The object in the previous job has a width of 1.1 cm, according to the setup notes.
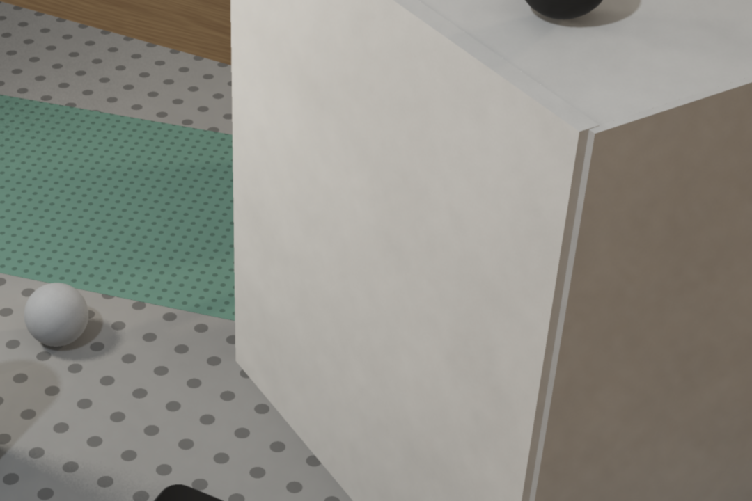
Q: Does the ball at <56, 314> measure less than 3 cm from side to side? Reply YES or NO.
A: NO.
